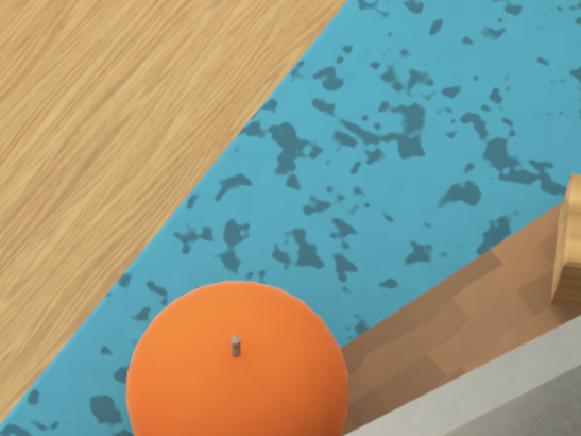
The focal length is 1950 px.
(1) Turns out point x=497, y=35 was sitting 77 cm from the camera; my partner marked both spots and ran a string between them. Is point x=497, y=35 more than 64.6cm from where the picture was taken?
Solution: yes
